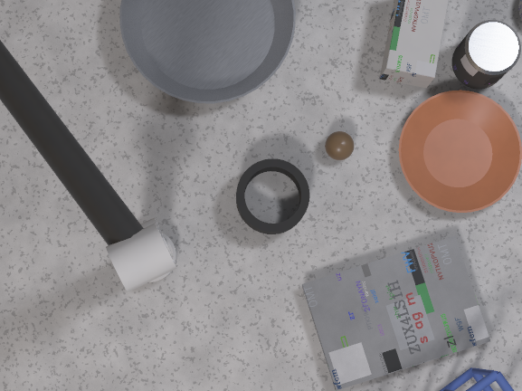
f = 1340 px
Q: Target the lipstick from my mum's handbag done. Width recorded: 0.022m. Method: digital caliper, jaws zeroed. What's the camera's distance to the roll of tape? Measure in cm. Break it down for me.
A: Physical size ≈ 9.7 cm
Endpoints: (236, 196), (308, 196)
Size in the image = 308 - 236 = 72 px
Distance from the camera = focal length × physical size / size in the image = 1340 × 9.7 / 72 = 180.5 cm
